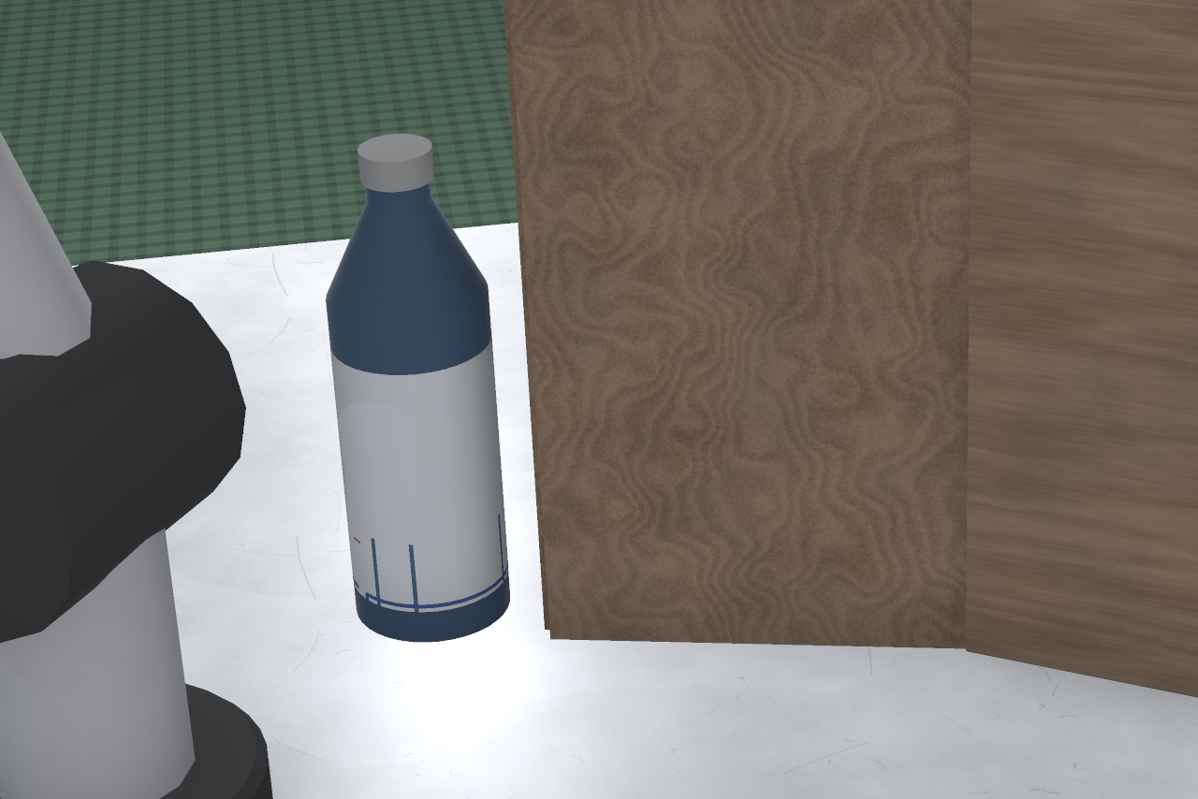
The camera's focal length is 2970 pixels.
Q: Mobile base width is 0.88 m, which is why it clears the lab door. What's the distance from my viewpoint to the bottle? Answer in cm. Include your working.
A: Physical size ≈ 6.6 cm
Edges: (335, 393), (494, 381)
Size in the image = sqrt((494 - 335)^2 + (393 - 381)^2) = 159 px
Distance from the camera = focal length * physical size / size in the image = 2970 * 6.6 / 159 = 123.3 cm
